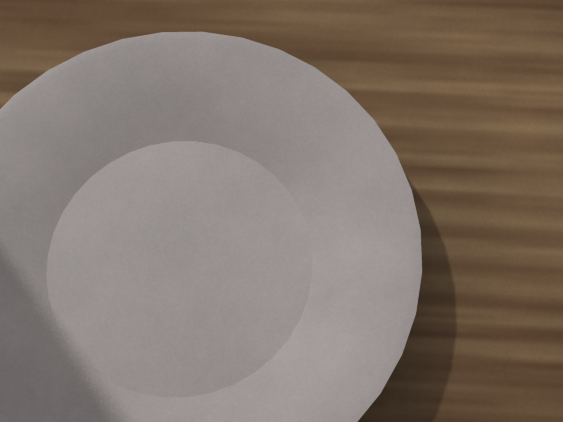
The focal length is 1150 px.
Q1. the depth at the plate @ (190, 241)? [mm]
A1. Approximately 346 millimeters.

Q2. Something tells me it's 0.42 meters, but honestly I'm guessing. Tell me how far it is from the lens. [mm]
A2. Approximately 346 millimeters.

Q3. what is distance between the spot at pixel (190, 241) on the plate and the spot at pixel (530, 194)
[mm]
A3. Approximately 104 millimeters.

